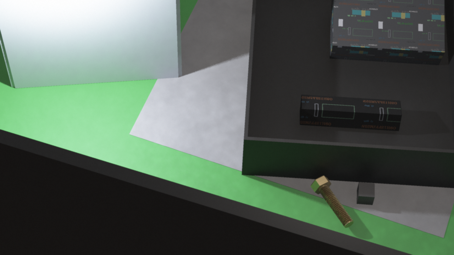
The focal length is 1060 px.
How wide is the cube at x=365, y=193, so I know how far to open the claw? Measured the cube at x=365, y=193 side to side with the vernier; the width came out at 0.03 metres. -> 0.03 metres
